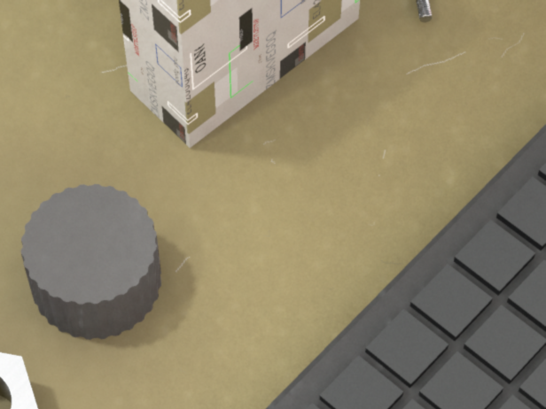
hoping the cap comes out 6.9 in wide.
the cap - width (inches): 1.5
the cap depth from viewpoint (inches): 18.4
